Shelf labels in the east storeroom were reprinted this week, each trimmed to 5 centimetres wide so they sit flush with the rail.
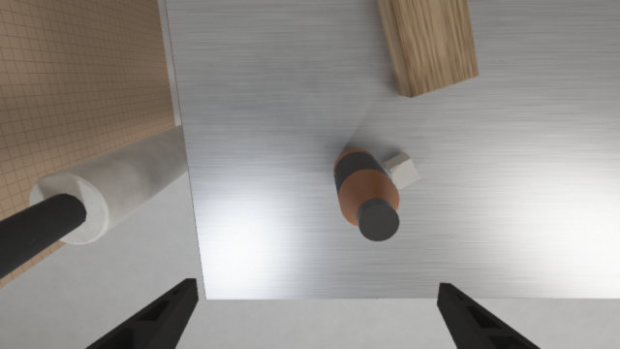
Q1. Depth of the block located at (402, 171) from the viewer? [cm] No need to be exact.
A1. 33 centimetres

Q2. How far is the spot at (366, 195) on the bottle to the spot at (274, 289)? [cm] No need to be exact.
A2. 23 centimetres

